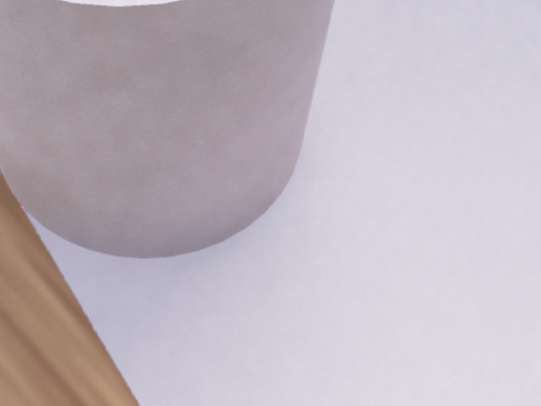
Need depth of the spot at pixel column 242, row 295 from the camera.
It's about 69.8 centimetres away.
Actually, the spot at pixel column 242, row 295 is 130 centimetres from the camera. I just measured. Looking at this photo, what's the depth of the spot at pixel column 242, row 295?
No need to estimate: it's 130 centimetres.
